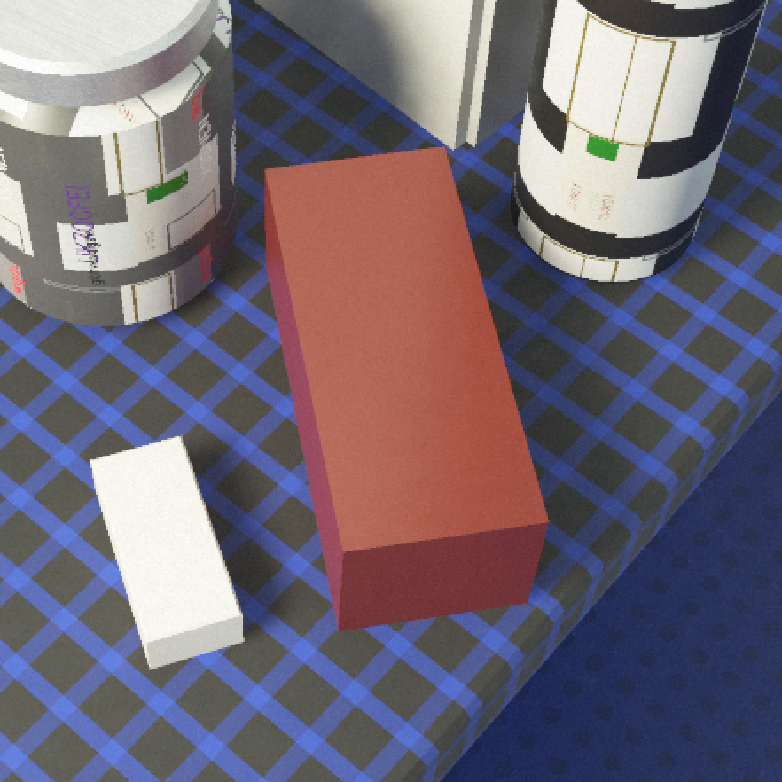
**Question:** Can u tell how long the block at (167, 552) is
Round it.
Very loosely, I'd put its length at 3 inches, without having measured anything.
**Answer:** approximately 2 inches

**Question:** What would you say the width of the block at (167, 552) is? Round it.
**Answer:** approximately 1 inch

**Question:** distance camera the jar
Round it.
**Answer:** approximately 17 inches

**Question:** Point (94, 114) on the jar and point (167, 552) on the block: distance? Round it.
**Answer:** approximately 4 inches

